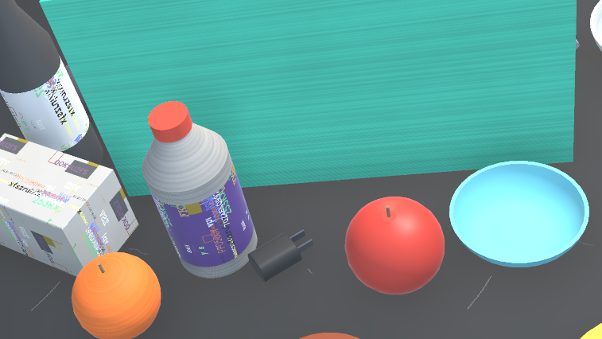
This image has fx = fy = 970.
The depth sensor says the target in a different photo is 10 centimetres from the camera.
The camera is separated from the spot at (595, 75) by 86 centimetres.
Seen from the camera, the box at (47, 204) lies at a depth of 77 centimetres.
